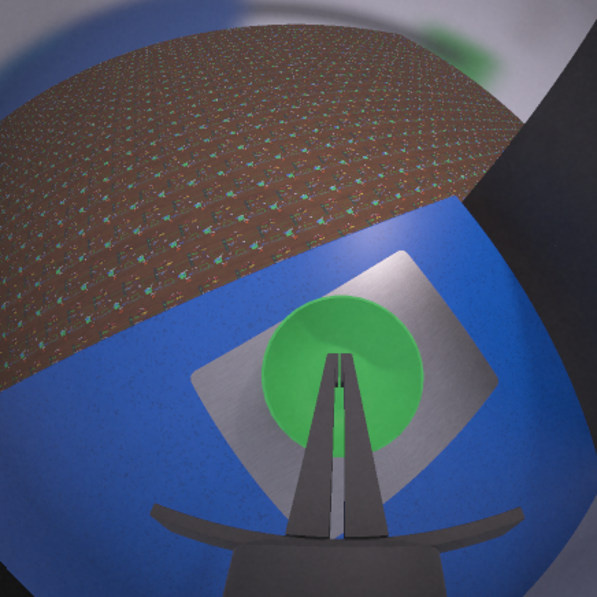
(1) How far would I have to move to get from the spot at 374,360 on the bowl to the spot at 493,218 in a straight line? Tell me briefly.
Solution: Estimated: 472 millimeters.
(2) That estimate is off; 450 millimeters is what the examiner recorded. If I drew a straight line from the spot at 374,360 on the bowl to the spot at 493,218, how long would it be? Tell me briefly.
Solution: 450 millimeters
